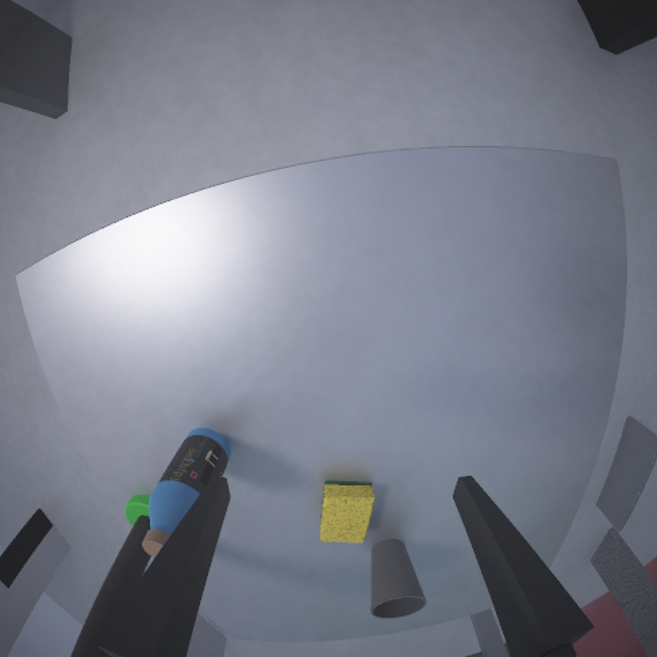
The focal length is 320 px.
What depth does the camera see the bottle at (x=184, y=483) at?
24.2 centimeters
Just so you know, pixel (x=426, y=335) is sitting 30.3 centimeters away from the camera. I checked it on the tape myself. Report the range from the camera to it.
30.3 centimeters
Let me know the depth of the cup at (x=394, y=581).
30.6 centimeters
